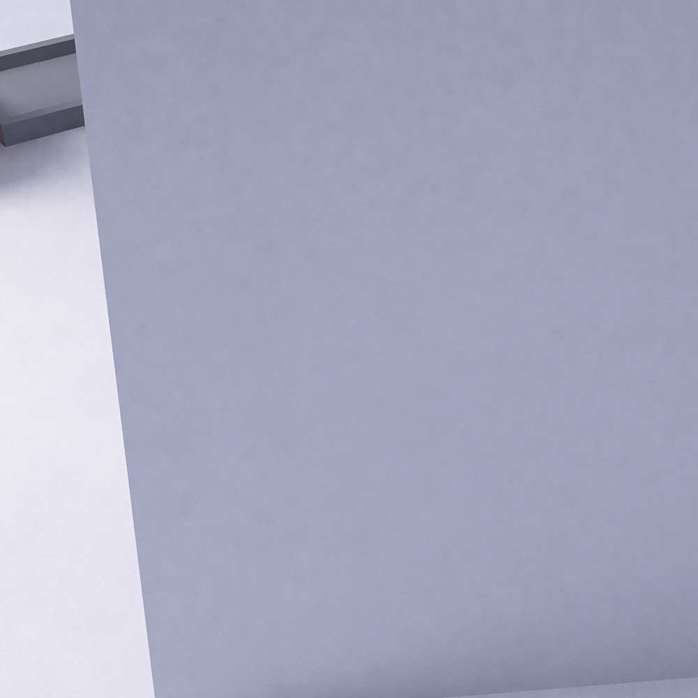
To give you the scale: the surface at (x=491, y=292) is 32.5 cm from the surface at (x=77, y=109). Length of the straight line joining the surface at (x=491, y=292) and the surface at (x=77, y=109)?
32.5 cm
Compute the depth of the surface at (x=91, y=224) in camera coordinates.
48.8 cm
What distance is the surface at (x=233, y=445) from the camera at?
27 cm
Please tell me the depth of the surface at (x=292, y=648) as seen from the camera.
29.8 cm
